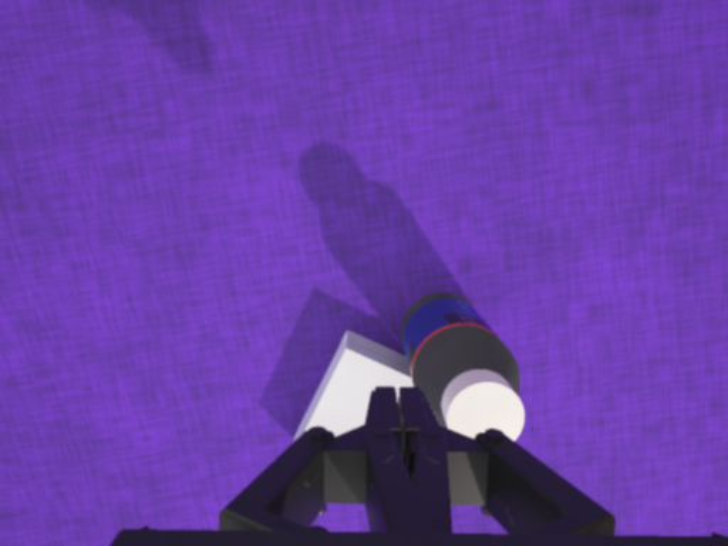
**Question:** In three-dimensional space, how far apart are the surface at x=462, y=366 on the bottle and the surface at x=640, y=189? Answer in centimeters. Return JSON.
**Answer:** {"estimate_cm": 16.4}

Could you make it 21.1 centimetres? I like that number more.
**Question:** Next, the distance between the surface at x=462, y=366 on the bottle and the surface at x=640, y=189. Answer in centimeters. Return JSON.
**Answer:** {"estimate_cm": 16.4}

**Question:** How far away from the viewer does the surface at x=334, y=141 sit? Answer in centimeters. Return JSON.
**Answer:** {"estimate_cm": 27.9}

